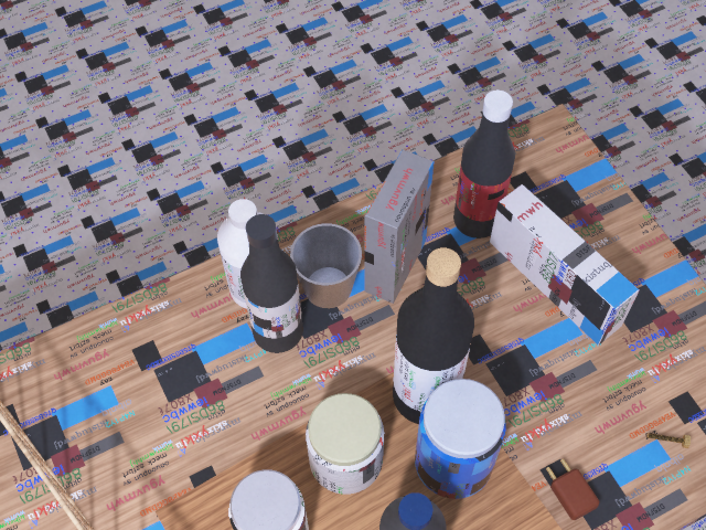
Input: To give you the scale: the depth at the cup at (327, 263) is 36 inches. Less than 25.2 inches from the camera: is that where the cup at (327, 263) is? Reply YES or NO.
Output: NO
